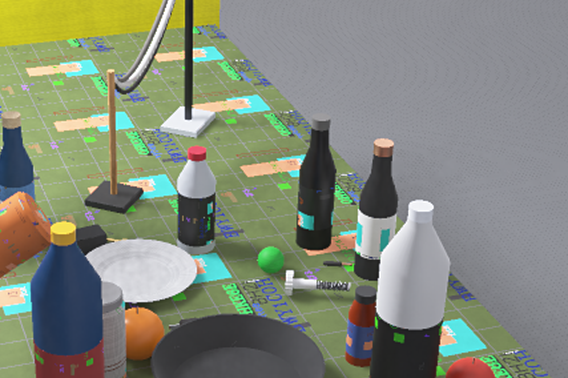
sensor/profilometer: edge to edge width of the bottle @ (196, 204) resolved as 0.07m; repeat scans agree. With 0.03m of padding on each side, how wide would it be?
0.13m.
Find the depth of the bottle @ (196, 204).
2.36m.
